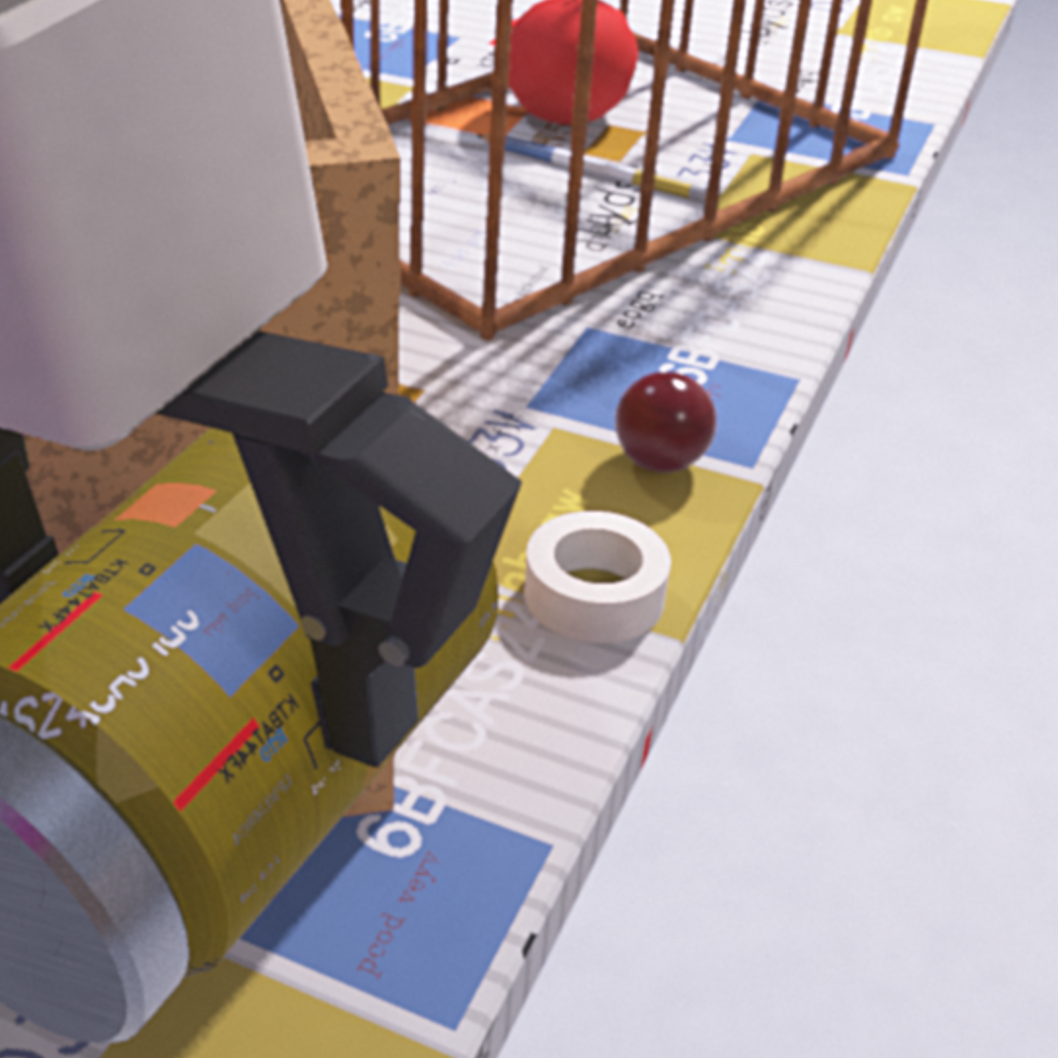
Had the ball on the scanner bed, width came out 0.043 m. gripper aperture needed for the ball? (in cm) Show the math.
True span = 4.3 cm, as given
Answer: 4.3 cm
